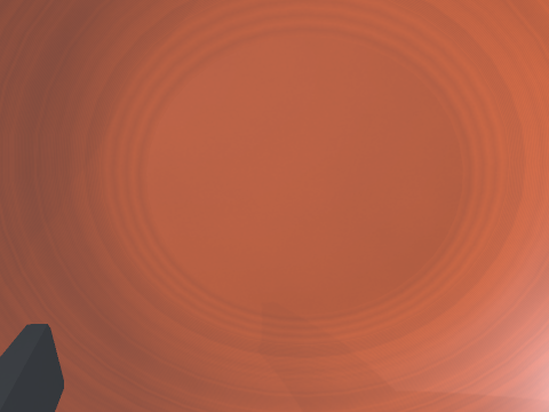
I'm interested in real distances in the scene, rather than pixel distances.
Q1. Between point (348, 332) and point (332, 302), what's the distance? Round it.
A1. 1 centimeter.

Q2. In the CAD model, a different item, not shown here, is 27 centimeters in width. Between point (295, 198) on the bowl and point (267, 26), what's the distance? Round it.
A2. 4 centimeters.

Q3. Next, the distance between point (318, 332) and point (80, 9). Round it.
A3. 11 centimeters.

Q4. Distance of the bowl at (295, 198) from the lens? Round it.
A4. 15 centimeters.

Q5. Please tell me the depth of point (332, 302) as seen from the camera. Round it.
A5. 17 centimeters.

